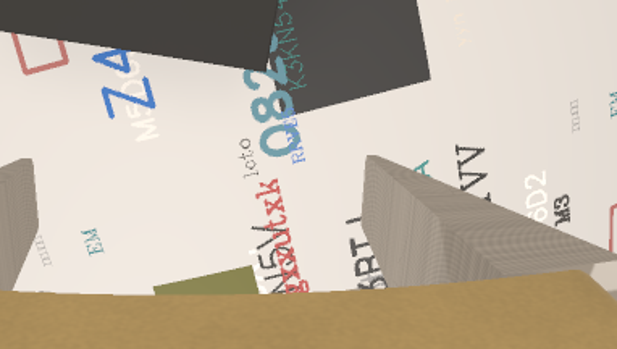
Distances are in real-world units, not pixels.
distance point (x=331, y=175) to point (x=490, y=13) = 9.7 cm.
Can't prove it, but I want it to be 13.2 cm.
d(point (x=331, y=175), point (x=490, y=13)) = 9.7 cm.
